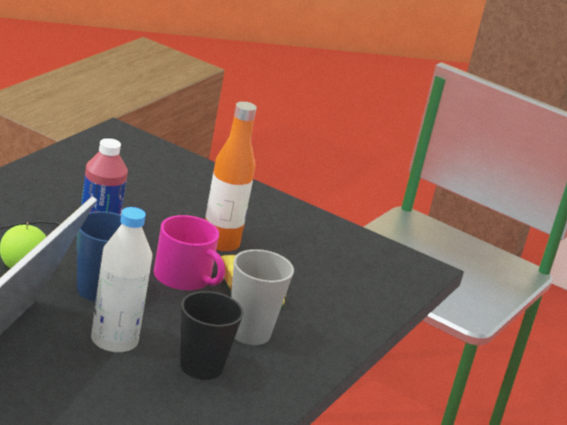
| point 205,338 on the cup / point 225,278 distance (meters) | 0.26 |
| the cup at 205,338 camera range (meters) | 1.67 |
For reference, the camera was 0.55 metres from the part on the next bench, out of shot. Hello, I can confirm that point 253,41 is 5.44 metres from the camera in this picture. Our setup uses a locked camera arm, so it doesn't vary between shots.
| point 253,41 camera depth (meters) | 5.44 |
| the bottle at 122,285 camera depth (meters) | 1.68 |
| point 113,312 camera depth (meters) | 1.7 |
